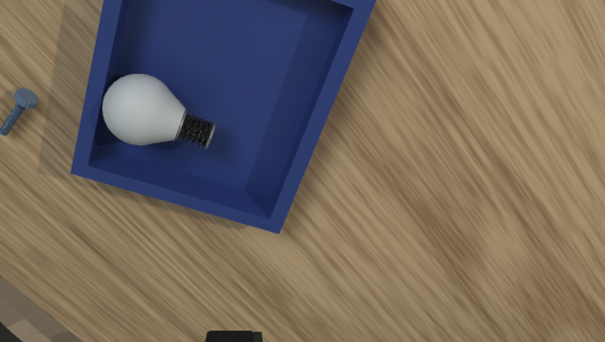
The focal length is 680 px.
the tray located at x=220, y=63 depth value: 13.6 inches.
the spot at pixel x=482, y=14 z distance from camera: 13.1 inches.
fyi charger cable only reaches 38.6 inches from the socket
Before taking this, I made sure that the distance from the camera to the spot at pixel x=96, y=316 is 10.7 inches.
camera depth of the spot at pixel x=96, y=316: 10.7 inches.
